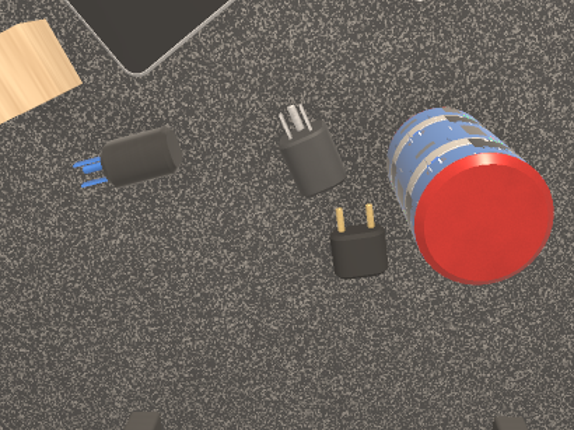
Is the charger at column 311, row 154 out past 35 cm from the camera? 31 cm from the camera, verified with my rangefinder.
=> No.
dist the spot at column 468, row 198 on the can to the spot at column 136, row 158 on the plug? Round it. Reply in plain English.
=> I get 15 cm.
